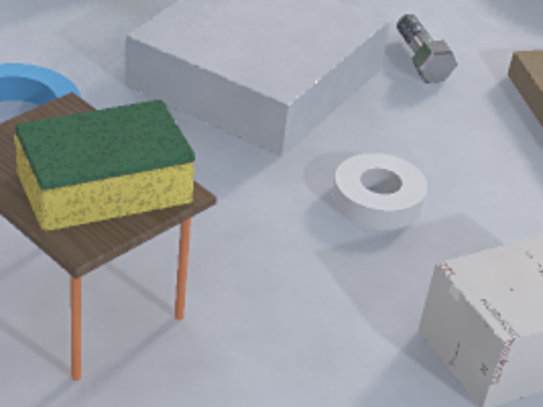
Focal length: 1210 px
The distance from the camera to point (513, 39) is 115 cm.
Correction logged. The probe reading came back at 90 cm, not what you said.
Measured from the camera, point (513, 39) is 90 cm away.
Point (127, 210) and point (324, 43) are 27 cm apart.
